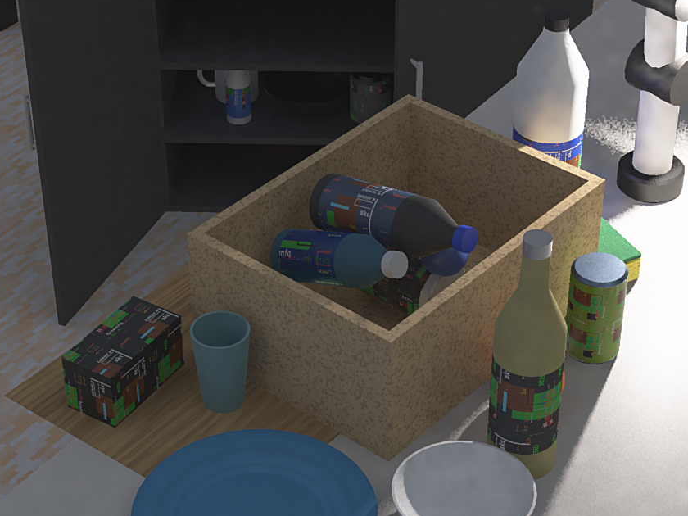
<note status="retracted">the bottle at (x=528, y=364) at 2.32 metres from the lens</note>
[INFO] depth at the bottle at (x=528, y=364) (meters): 1.82
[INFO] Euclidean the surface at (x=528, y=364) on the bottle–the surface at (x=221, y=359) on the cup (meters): 0.35
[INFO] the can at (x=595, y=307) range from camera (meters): 2.02
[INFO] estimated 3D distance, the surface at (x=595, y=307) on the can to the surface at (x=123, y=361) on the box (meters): 0.54
